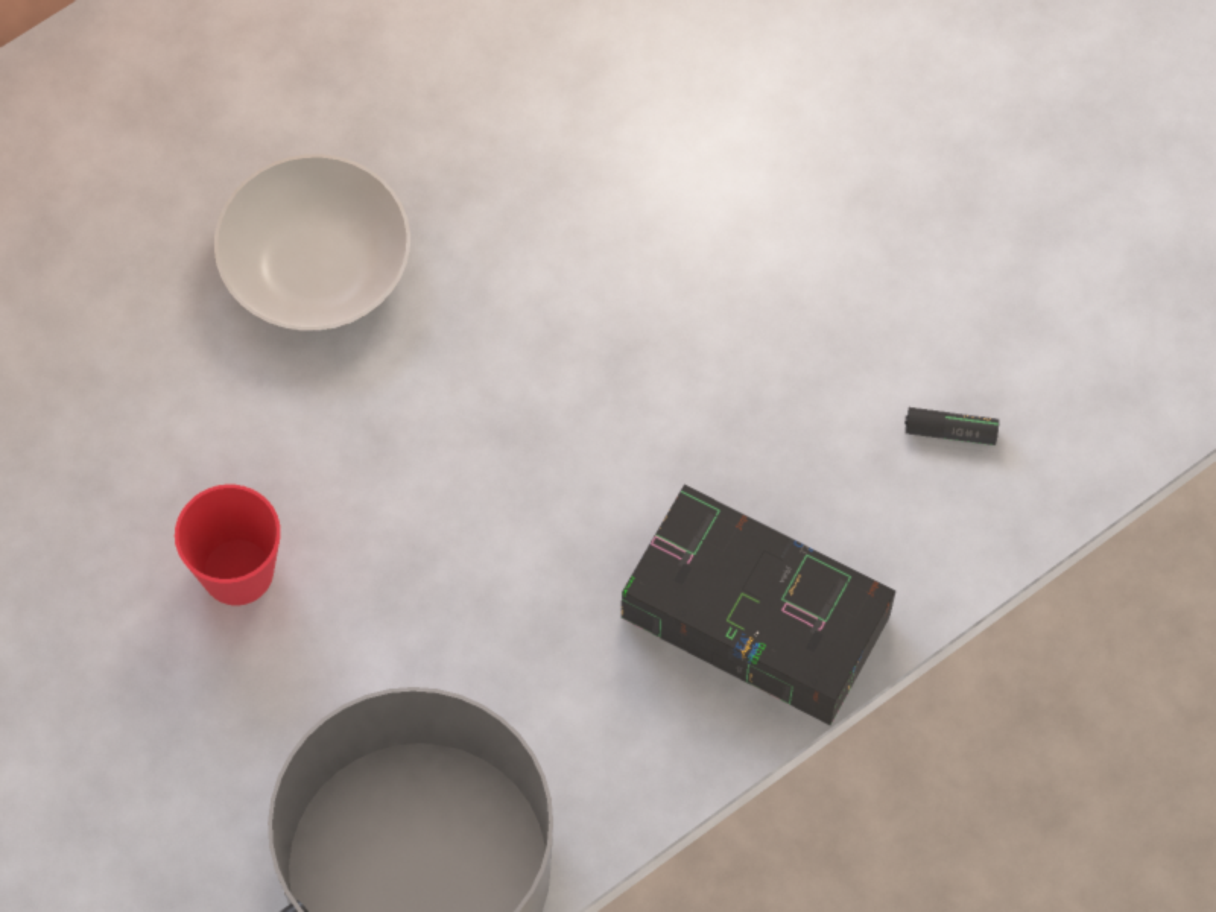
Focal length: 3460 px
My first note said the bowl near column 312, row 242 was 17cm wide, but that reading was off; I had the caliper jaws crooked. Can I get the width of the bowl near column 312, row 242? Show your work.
Depth ≈ 268.7 cm
Opposite edges: (215, 242), (409, 242)
Apparent span = 409 − 215 = 194 px
True span = depth × apparent span ÷ focal length = 268.7 × 194 ÷ 3460 = 15.1 cm
